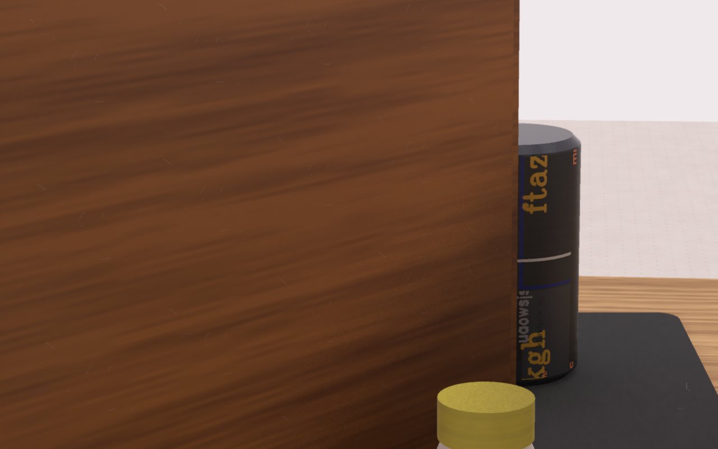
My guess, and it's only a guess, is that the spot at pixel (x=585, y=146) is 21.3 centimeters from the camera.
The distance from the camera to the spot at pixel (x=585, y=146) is 504.4 centimeters.
